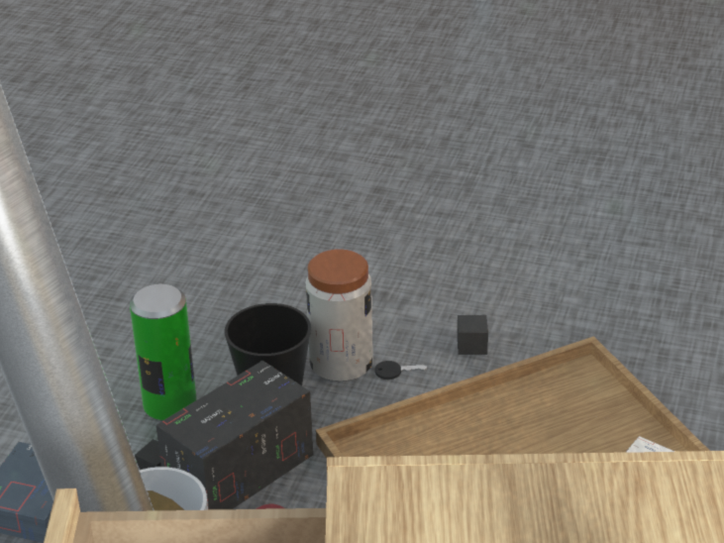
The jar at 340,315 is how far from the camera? 58.6 inches
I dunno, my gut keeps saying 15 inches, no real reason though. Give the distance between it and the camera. 58.6 inches
